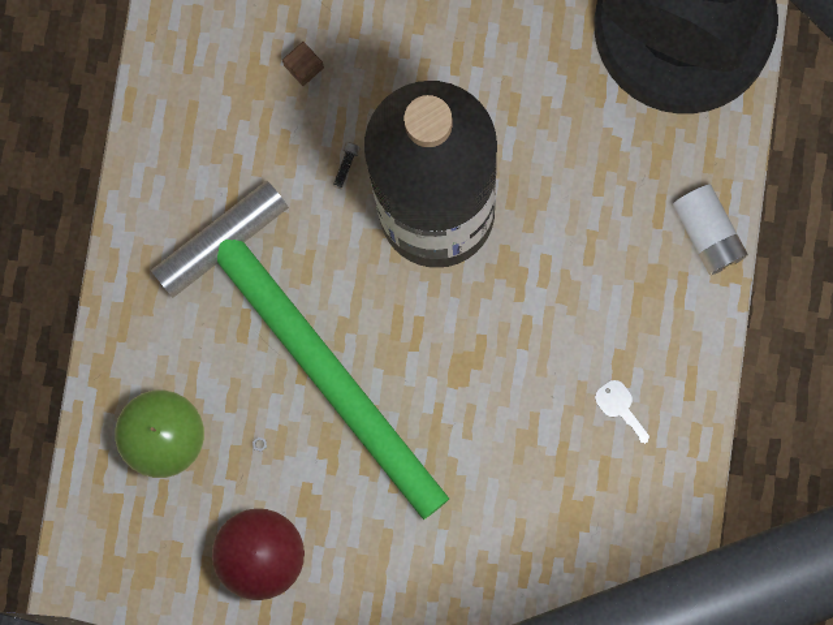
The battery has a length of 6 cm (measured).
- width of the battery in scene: 3 cm.
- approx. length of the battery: 6 cm.
